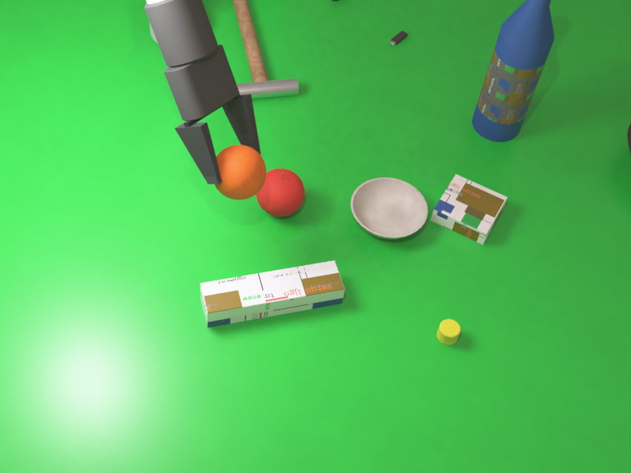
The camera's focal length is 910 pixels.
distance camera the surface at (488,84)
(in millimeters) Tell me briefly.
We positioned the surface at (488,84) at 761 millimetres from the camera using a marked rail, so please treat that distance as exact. Using the given value, 761 millimetres.
